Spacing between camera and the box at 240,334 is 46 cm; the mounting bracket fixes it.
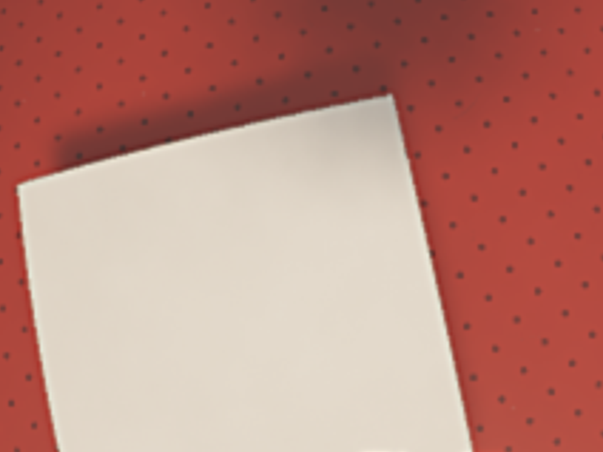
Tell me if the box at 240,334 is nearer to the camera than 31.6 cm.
Nope.
